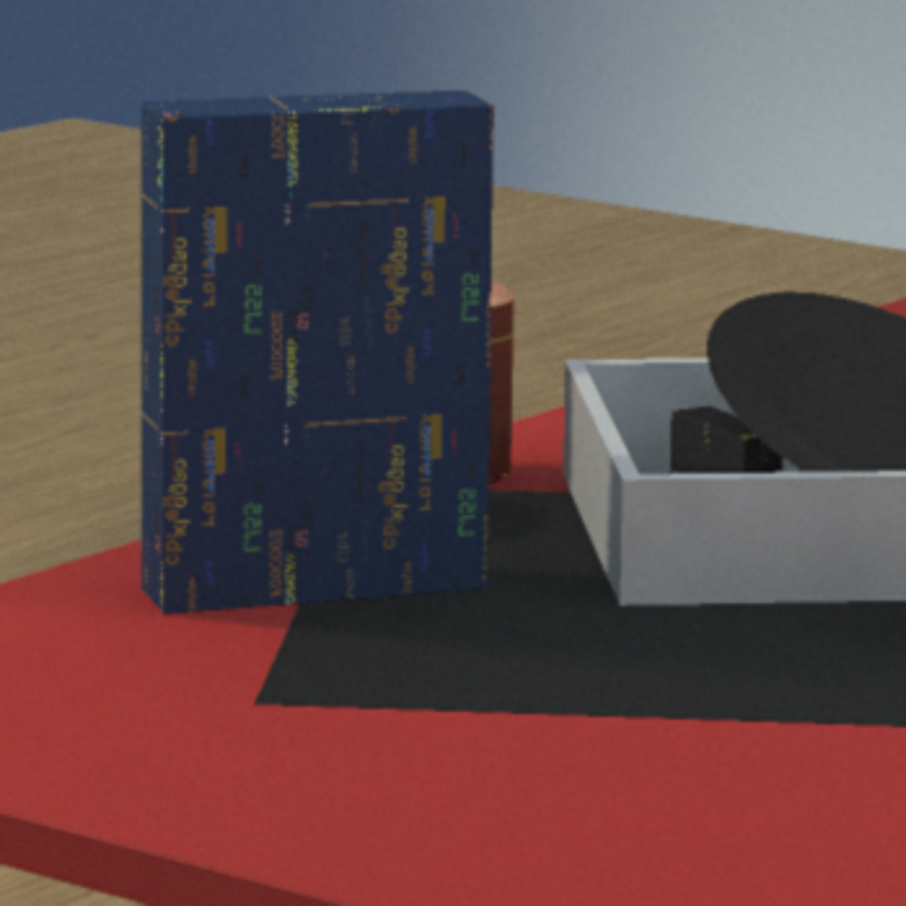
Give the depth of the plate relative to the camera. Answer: ~2.76m
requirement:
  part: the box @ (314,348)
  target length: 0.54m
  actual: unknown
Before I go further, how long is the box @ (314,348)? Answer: ~0.29m
